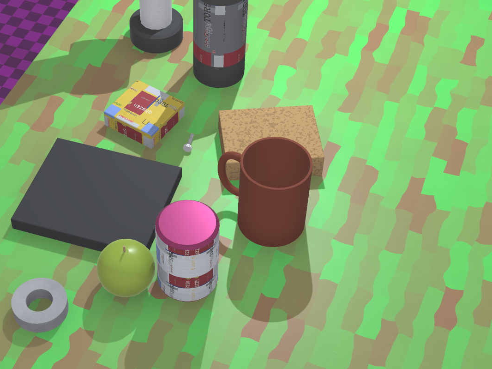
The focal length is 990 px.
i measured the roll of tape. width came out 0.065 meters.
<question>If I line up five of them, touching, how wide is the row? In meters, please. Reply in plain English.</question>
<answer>That would be 0.325 meters.</answer>
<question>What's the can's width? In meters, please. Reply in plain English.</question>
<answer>The span of the can from edge to edge is 0.072 meters.</answer>
